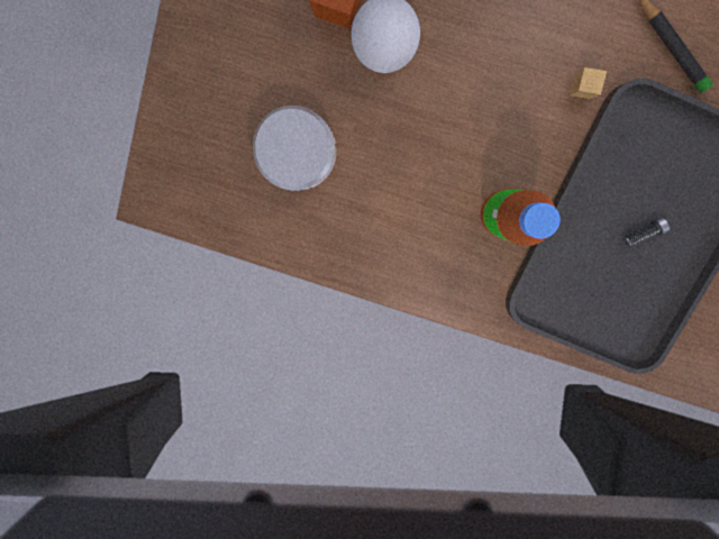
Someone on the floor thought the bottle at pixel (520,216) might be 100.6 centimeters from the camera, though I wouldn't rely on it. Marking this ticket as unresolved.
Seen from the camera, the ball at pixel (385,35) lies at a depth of 38.6 centimeters.
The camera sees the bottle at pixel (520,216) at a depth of 37.5 centimeters.
